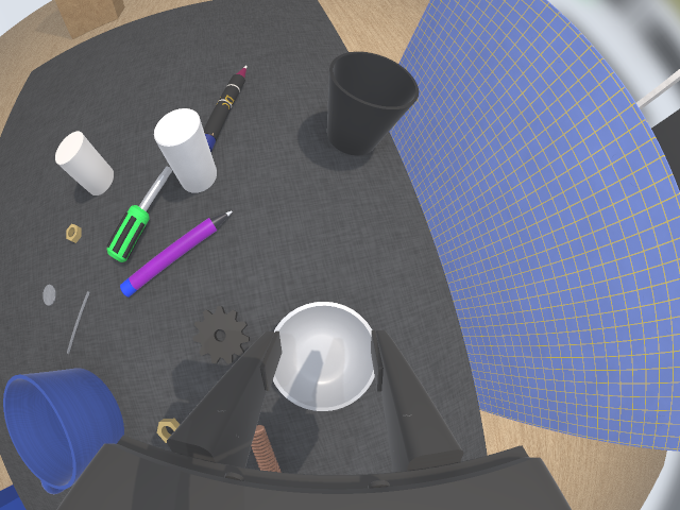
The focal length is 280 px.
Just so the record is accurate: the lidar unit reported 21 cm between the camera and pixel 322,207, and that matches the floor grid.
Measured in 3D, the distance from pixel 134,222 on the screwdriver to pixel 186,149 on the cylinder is 7 cm.
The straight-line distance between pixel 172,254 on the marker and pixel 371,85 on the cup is 21 cm.
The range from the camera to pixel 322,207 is 21 cm.
